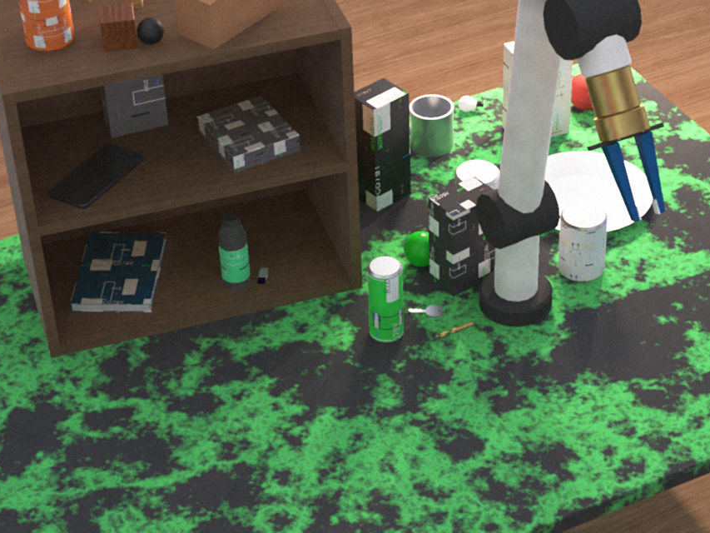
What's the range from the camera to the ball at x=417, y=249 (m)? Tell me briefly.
About 2.87 meters.
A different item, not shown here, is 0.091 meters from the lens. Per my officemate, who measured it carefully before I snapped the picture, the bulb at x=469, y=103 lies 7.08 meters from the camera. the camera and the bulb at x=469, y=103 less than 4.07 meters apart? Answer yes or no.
no
